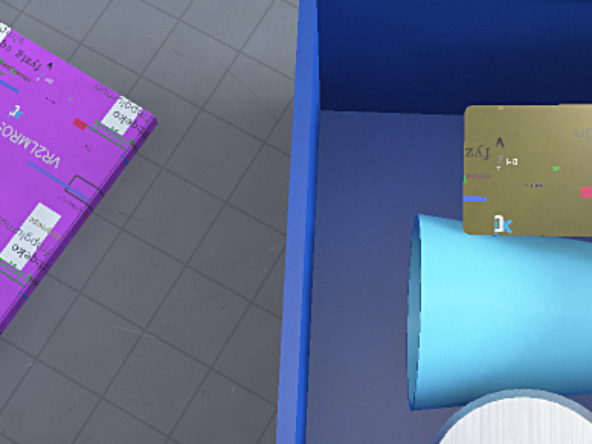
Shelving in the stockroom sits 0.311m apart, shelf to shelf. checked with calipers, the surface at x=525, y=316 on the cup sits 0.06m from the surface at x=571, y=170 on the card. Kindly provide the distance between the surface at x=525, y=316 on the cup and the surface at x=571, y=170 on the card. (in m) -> 0.06m
